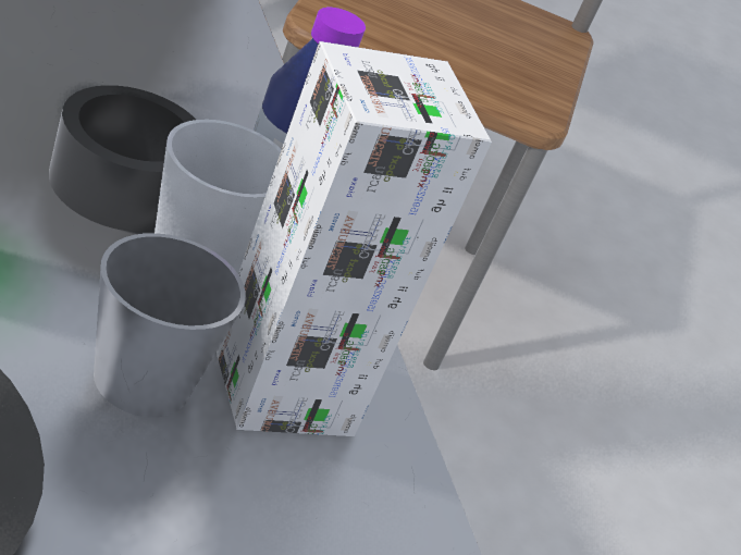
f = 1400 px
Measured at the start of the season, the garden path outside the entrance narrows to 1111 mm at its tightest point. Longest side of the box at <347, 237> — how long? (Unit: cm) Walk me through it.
Depth ≈ 76.7 cm
Endpoints: (286, 432), (417, 57)
Span in pixels = √((417 − 286)² + (432 − 57)²) = 397 px
Actual span = depth × span in pixels / focal length = 76.7 × 397 / 1400 = 21.7 cm
